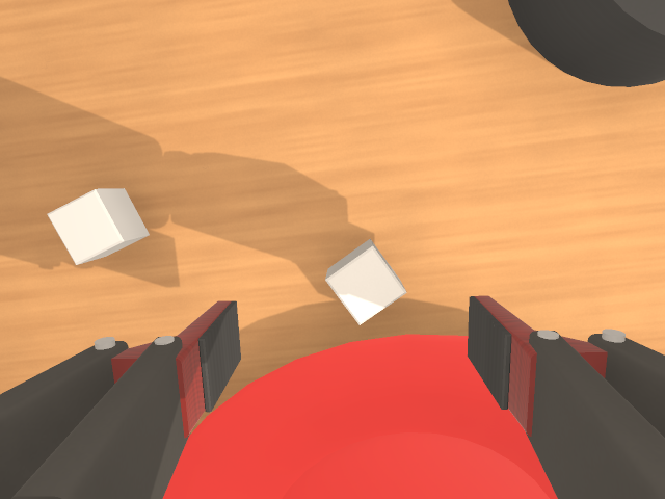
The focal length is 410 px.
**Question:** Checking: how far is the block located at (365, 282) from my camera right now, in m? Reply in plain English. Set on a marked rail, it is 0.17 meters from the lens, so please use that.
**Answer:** According to the information above, 0.17 meters.

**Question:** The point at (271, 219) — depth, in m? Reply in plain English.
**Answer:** The depth is 0.192 meters.

